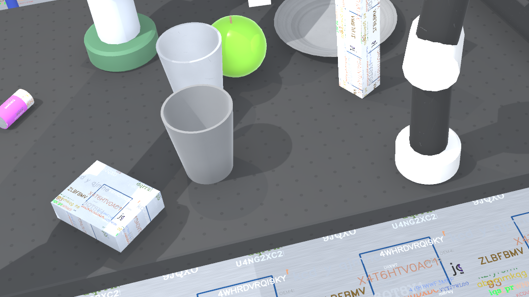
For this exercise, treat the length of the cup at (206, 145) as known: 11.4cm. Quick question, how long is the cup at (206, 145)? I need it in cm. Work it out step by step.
Physical size ≈ 11.4 cm (as stated)
Answer: 11.4 cm
